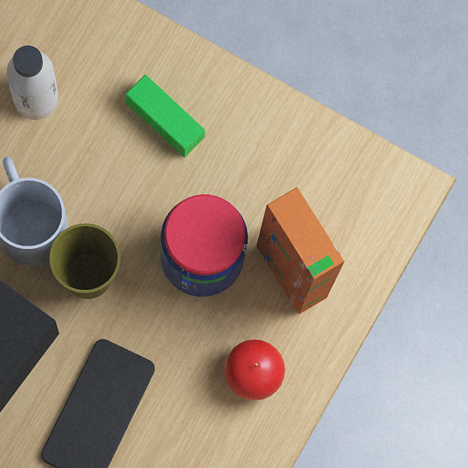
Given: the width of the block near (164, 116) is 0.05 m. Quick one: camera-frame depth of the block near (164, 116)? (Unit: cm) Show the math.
Real span ~ 5.0 cm (from the question)
Edges: (153, 128), (176, 103)
Apparent span = sqrt((176 - 153)**2 + (128 - 103)**2) = 34 px
Focal length ~ 1910 px
Depth = focal length * real span / apparent span = 1910 * 5.0 / 34 = 280.9 cm
